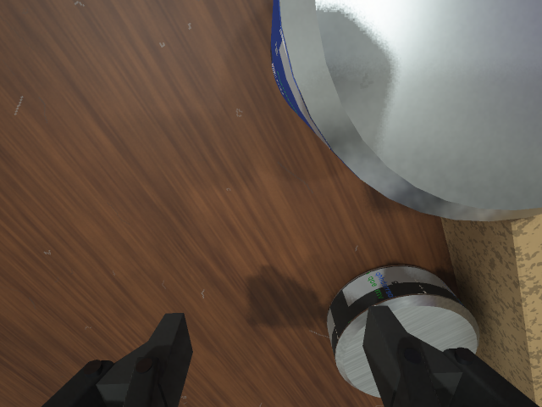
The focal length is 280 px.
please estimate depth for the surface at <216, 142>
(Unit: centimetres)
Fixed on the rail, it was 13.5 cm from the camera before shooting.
13.5
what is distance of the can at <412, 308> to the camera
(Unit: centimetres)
13.6
